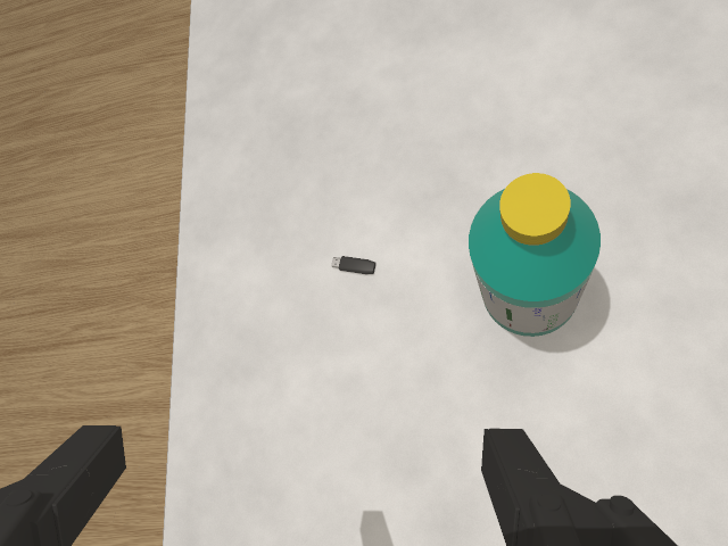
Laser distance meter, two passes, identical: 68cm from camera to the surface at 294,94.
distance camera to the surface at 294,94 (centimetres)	68
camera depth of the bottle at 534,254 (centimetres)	35
